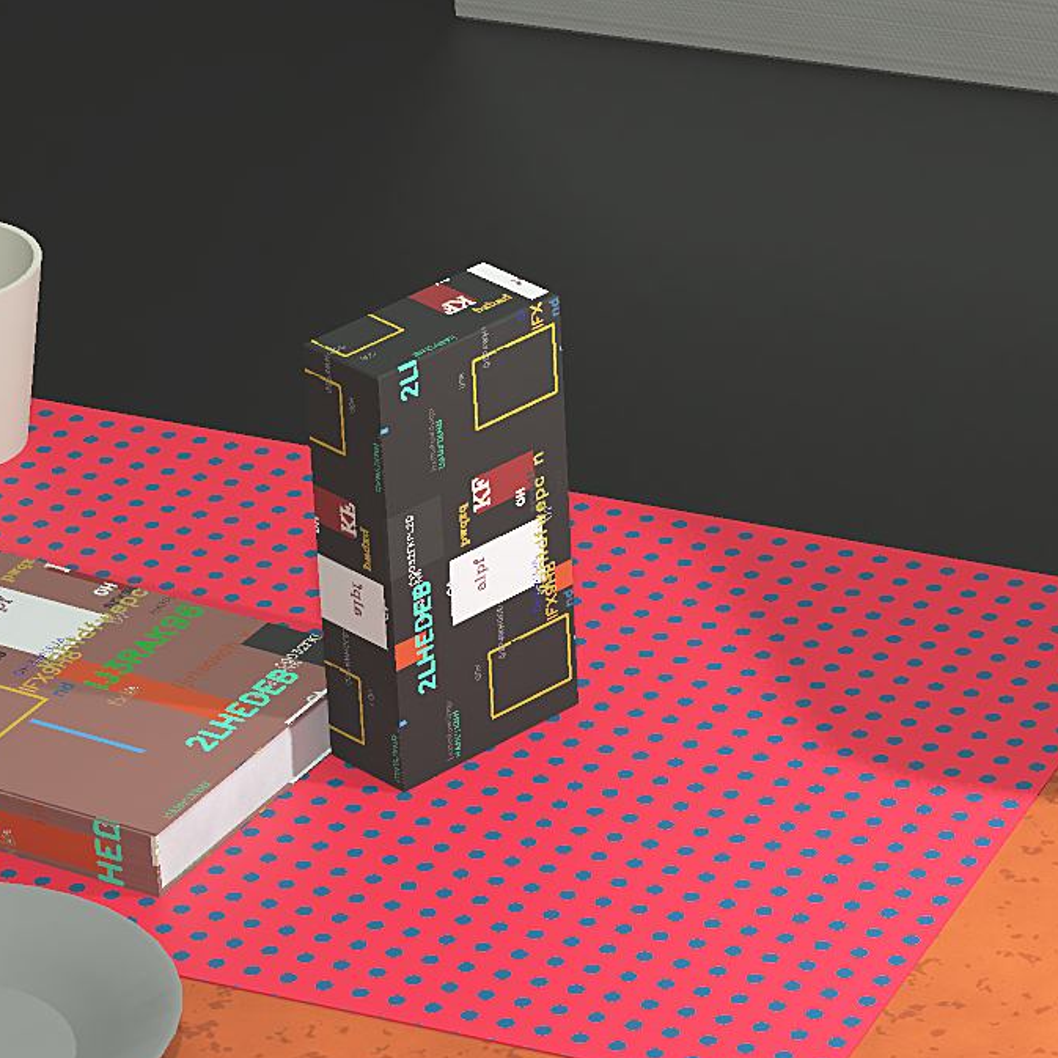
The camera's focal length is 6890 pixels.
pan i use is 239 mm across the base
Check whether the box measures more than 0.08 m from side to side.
yep
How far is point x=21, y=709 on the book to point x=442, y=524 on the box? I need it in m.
My estimate is 0.17 m.
